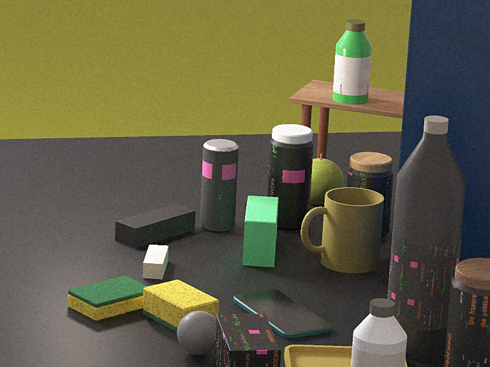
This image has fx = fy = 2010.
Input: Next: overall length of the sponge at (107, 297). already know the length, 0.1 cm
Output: 0.1 cm can't be right. It looks like about 0.1 meters.
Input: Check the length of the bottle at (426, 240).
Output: 0.32 meters
